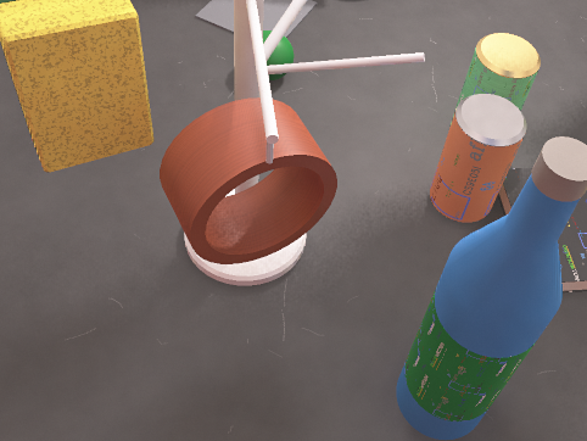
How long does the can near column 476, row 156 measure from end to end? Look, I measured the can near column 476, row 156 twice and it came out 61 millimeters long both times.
61 millimeters
